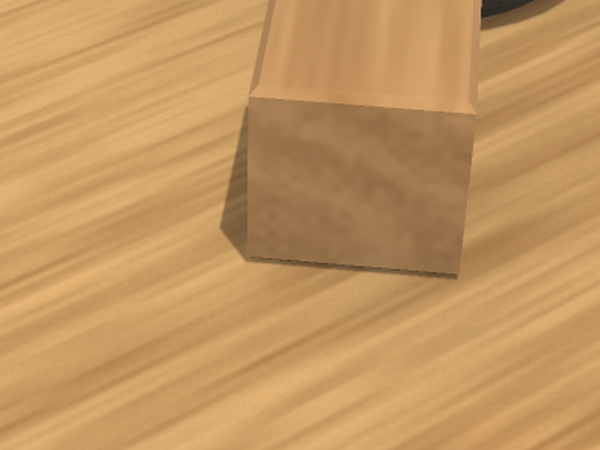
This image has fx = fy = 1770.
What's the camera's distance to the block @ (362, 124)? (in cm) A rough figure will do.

approximately 26 centimetres

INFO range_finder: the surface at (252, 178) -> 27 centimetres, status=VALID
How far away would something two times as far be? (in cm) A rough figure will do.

54 centimetres

